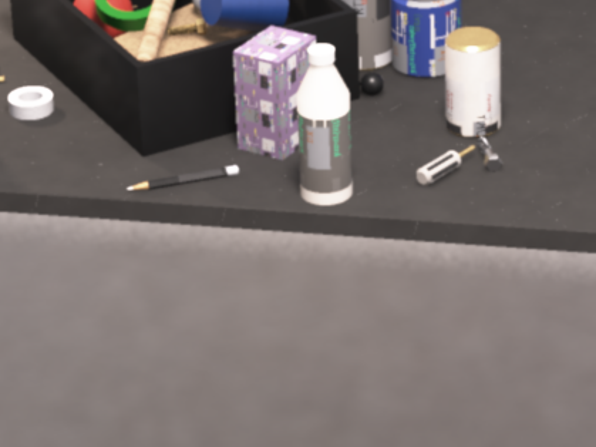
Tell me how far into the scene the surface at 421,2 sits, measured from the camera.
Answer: approximately 3.69 meters
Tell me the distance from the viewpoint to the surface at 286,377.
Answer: approximately 4.82 meters
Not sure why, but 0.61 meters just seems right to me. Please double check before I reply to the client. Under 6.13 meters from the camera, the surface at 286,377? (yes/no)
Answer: yes
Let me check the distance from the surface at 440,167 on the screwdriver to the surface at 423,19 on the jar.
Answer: approximately 0.28 meters
